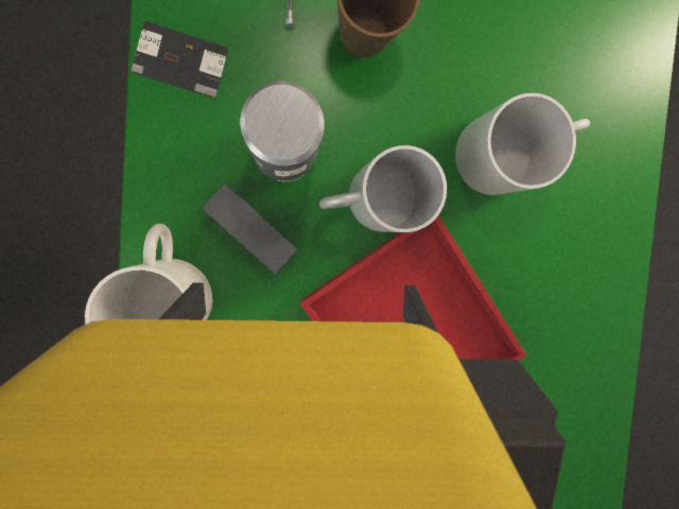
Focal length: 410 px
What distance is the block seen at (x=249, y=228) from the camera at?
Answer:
About 42.3cm
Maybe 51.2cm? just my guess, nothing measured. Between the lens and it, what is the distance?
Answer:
About 42.3cm
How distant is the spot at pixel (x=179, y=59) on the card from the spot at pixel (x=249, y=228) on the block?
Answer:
About 18.8cm
